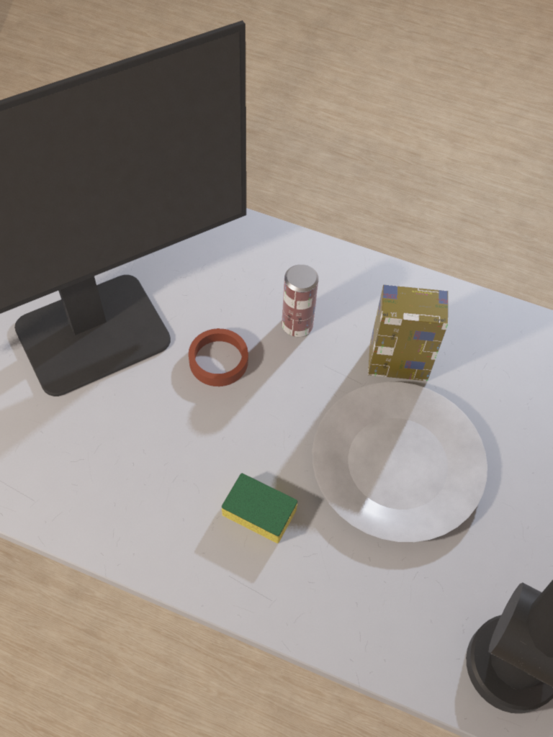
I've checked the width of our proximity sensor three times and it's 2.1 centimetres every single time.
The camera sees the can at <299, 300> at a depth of 129.8 centimetres.
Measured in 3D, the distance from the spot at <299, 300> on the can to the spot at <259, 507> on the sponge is 32.5 centimetres.
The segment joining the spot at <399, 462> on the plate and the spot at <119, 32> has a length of 243.4 centimetres.
